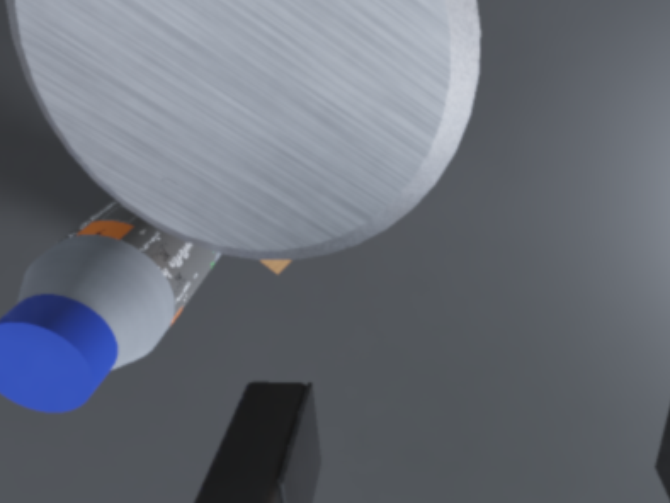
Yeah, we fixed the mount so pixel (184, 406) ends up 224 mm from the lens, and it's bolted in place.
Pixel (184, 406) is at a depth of 224 mm.
